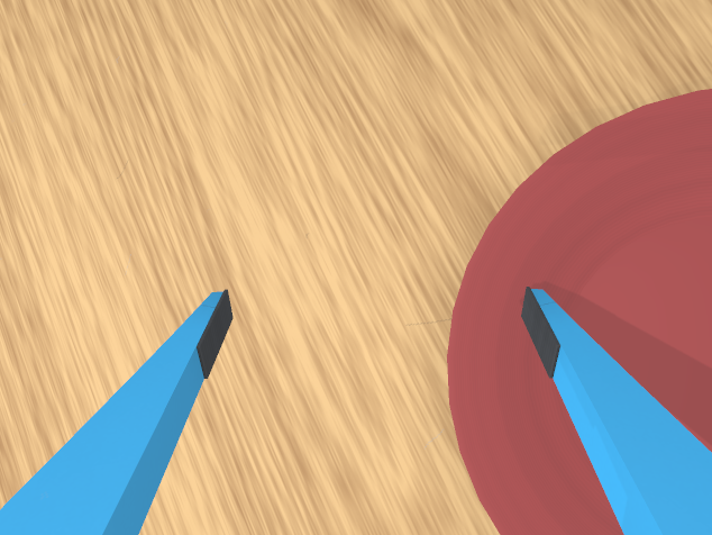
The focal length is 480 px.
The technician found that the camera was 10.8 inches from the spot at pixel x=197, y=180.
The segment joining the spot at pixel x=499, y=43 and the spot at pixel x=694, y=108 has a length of 3.7 inches.
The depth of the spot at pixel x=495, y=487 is 8 inches.
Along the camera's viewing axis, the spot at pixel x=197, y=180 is 10.8 inches out.
